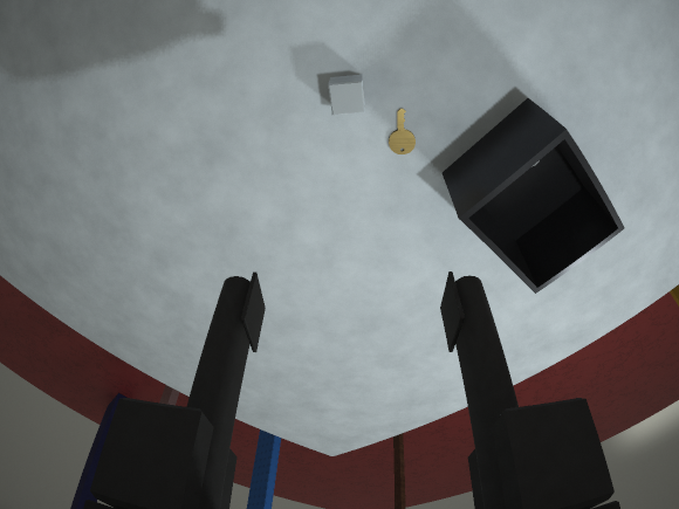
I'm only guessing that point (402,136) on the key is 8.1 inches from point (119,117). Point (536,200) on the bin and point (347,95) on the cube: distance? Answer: 9.9 inches
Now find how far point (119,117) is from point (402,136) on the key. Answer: 12.4 inches
